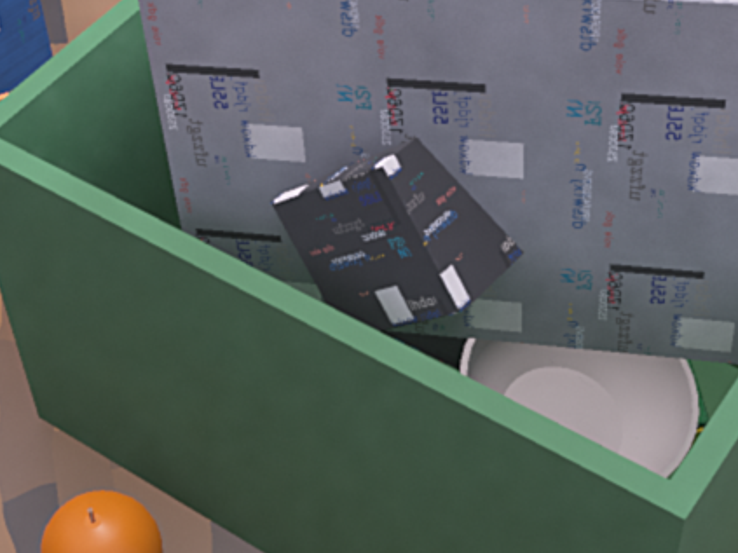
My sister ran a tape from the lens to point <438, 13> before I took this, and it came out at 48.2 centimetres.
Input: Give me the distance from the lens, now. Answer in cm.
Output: 48.2 centimetres.
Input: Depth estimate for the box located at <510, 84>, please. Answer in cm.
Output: 49.6 centimetres.
